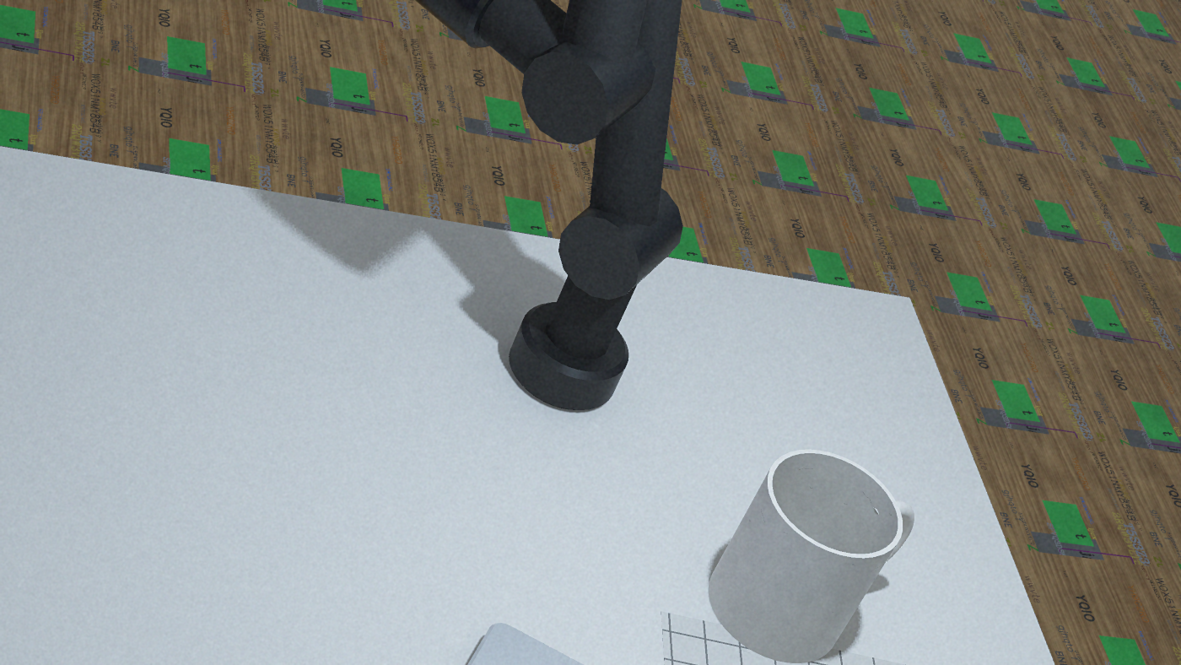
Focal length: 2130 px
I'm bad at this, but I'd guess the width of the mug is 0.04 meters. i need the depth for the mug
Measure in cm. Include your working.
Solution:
Real size: about 8.5 cm
Opposite edges: (744, 515), (863, 597)
Size in pixels = sqrt((863 - 744)^2 + (597 - 515)^2) = 145 px
Depth = focal length * real size / size in pixels = 2130 * 8.5 / 145 = 124.9 cm
